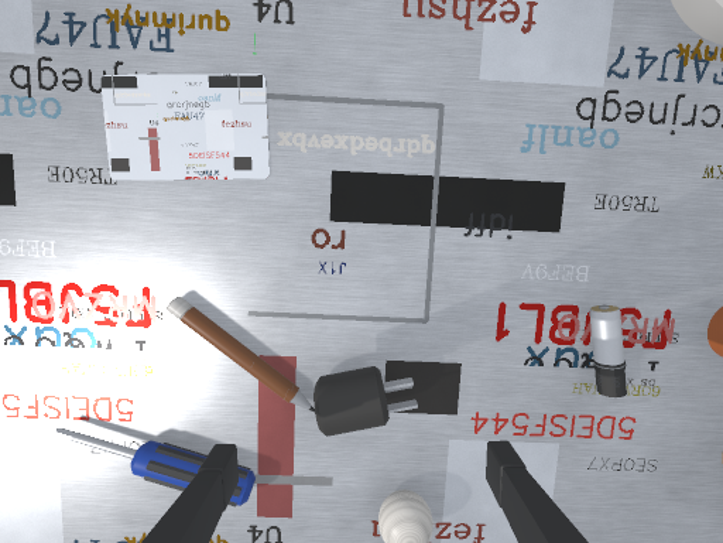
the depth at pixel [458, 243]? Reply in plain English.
Seen from the camera, pixel [458, 243] lies at a depth of 8 in.
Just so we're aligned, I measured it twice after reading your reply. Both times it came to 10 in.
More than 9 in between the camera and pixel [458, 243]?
Yes
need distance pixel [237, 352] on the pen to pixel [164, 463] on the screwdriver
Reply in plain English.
Pixel [237, 352] on the pen and pixel [164, 463] on the screwdriver are 4 in apart.
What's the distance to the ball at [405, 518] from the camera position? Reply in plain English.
The depth of the ball at [405, 518] is 10 in.
